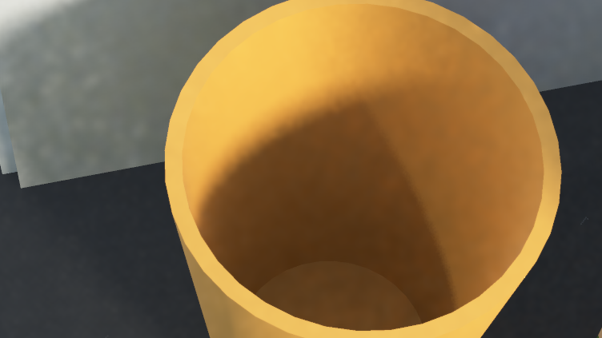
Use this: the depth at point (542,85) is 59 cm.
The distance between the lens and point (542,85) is 59 cm.
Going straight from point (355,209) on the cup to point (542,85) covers 8.6 cm.
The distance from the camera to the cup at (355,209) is 53.6 cm.
